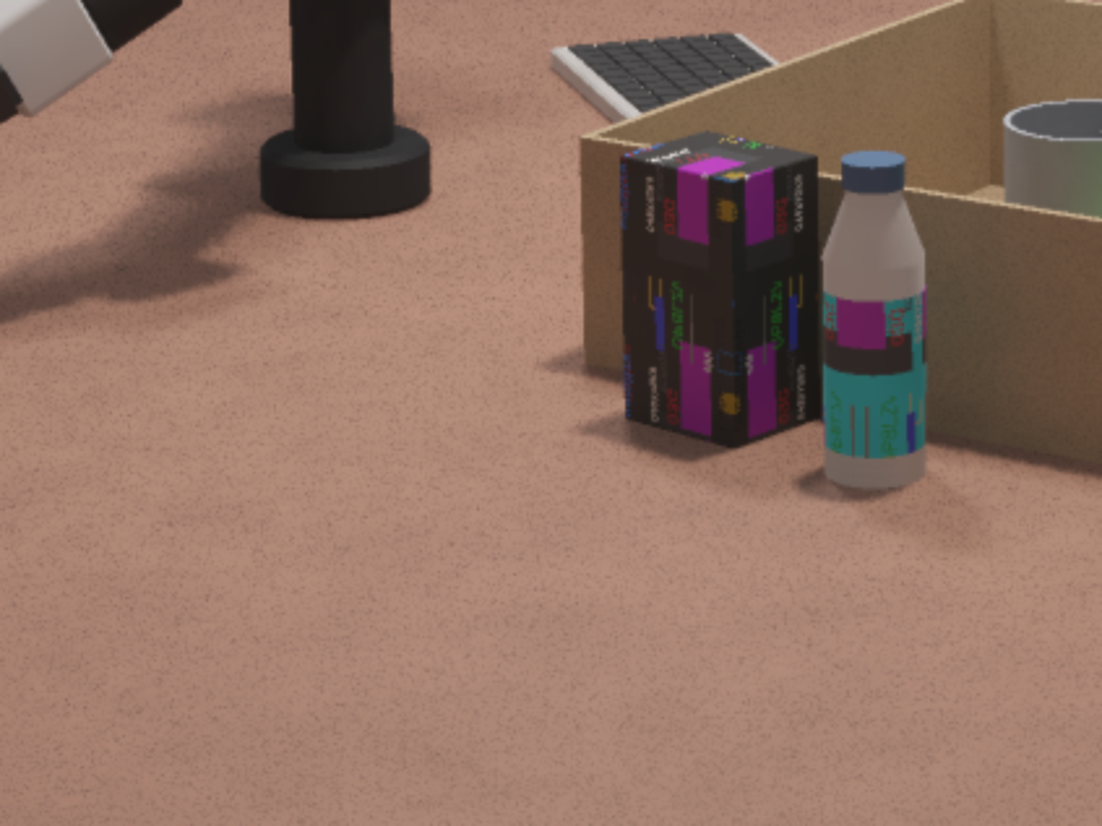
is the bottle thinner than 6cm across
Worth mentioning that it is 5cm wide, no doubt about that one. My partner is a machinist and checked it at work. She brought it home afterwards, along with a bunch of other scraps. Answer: yep
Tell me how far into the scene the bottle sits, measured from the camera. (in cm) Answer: 221
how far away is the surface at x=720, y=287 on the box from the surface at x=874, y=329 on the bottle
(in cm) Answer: 10
